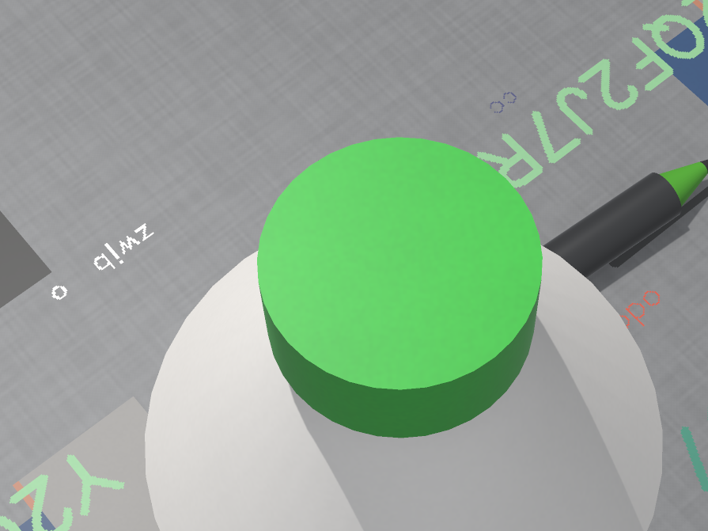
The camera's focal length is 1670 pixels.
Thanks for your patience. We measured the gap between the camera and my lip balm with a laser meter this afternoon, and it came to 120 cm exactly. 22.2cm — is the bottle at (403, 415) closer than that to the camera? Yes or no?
yes
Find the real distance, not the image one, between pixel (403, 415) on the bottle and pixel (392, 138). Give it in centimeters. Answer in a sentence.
I get 3.1cm.
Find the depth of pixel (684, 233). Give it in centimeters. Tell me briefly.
35.5cm or so.
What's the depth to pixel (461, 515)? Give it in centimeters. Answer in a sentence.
I'd estimate 19cm.
